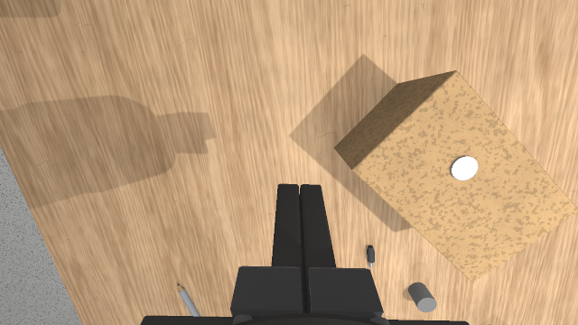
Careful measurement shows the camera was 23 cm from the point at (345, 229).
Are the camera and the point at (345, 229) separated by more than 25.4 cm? No.
